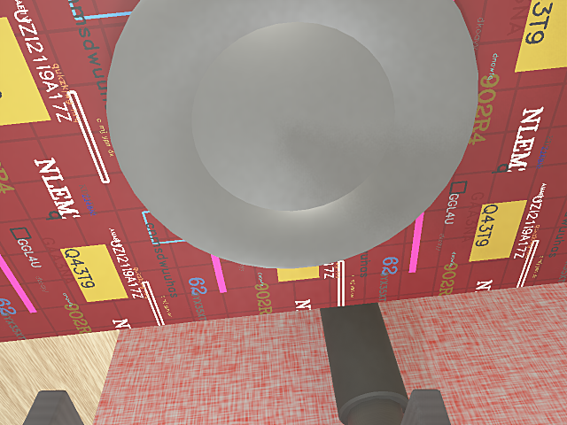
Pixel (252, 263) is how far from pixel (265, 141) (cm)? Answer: 11 centimetres
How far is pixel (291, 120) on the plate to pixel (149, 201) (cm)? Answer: 12 centimetres
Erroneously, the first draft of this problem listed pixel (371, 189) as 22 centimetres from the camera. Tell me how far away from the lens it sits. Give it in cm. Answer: 35 centimetres
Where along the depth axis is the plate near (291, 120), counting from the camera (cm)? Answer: 31 centimetres
